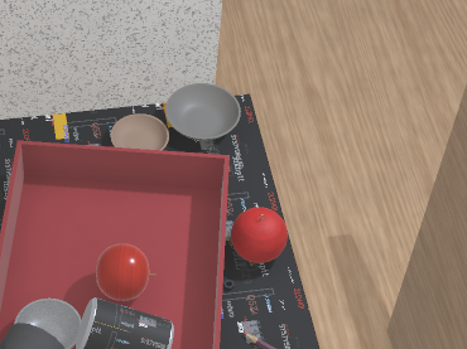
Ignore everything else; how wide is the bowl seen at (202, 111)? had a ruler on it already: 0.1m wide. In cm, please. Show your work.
Physical size = 10.0 cm (given)
So the width is 10.0 cm.
